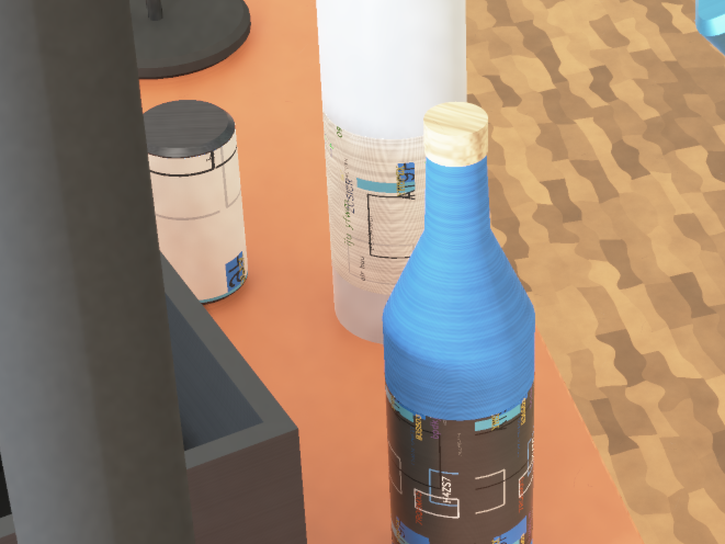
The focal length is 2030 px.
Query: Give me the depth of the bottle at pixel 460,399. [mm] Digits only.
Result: 992
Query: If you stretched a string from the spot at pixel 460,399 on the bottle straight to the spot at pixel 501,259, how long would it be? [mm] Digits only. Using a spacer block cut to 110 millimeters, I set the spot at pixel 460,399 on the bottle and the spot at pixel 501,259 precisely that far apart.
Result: 110
